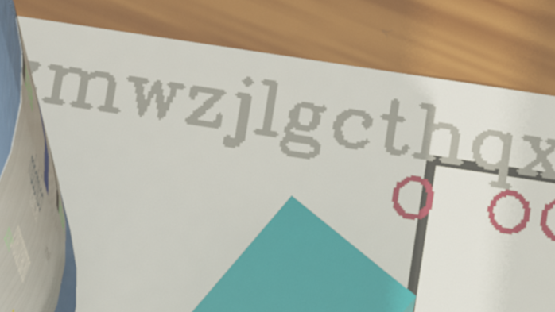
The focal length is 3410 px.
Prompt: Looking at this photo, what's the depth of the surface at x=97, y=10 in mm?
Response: 673 mm.

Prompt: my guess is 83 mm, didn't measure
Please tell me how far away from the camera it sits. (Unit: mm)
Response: 673 mm.

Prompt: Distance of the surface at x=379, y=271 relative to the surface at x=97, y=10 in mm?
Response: 86 mm.

